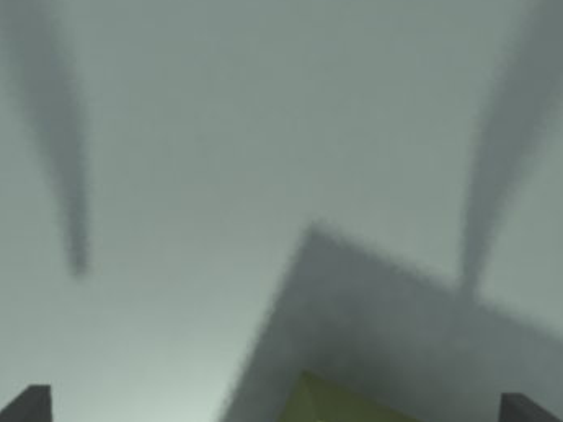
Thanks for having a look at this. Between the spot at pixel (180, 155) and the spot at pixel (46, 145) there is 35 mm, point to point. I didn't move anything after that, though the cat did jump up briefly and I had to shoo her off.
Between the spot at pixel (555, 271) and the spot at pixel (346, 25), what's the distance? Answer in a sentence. I get 83 mm.
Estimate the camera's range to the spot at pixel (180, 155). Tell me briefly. Depth: 135 mm.
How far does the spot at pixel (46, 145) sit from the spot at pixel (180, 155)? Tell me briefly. Straight line: 35 mm.
